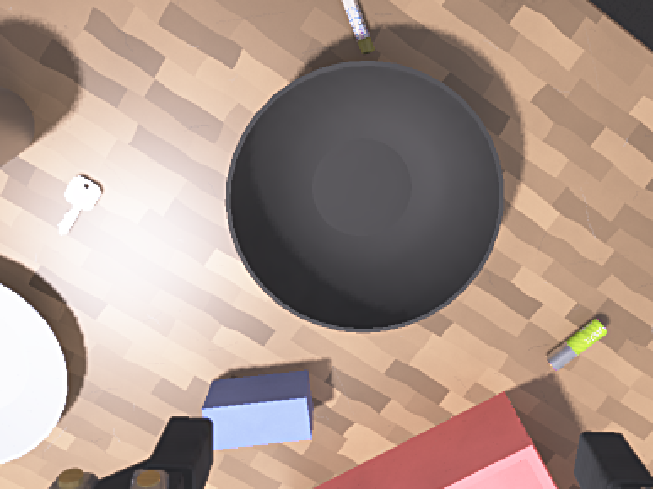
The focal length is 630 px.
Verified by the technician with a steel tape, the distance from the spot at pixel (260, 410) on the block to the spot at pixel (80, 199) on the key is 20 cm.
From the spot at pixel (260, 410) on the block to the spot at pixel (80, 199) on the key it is 20 cm.
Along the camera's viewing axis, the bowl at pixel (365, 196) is 45.6 cm out.
